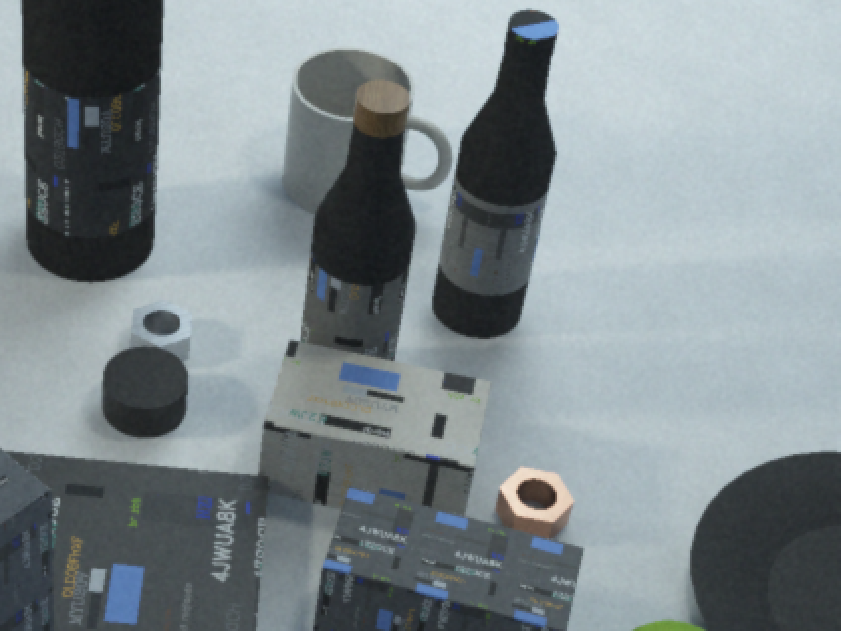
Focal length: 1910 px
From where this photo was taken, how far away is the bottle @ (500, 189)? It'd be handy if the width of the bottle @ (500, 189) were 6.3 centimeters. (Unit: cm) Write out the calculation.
Physical size ≈ 5.9 cm
Edge pixels: (457, 163), (550, 184)
Size in the image = √((550 − 457)² + (184 − 163)²) = 95 px
Distance from the camera = focal length × physical size / size in the image = 1910 × 5.9 / 95 = 118.6 cm
